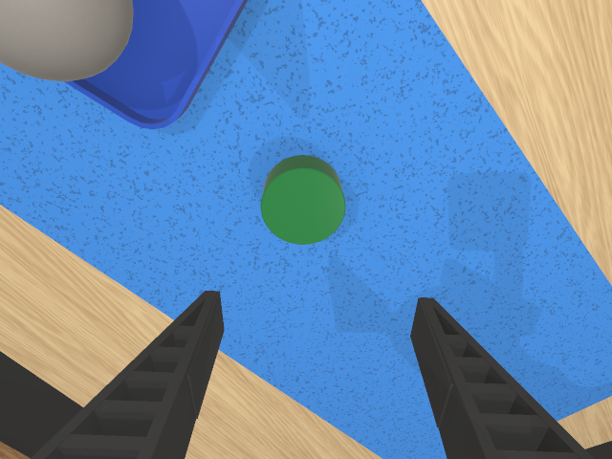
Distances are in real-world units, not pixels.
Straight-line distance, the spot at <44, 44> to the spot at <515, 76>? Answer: Looks like 7.6 inches.
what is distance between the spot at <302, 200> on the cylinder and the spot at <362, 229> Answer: Somewhere around 1.9 inches.
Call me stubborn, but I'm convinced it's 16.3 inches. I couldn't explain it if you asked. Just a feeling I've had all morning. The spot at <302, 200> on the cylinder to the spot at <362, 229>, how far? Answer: Straight line: 1.9 inches.
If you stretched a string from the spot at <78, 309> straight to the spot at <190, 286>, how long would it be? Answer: They're about 3.1 inches apart.
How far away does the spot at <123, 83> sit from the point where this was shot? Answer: 6.7 inches or so.
